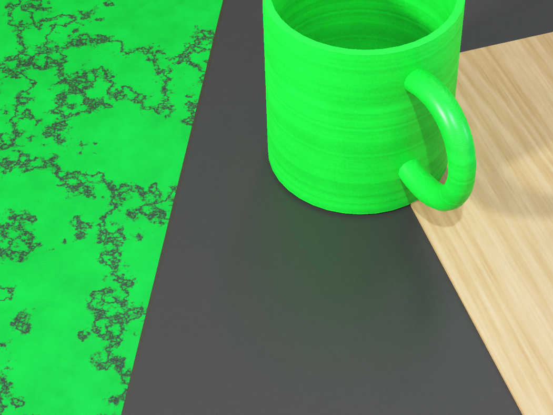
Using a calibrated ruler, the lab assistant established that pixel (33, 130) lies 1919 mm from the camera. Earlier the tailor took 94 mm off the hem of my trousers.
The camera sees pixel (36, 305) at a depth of 1686 mm.
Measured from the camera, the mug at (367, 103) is 466 mm away.
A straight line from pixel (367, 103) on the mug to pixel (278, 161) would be 61 mm long.
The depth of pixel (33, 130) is 1919 mm.
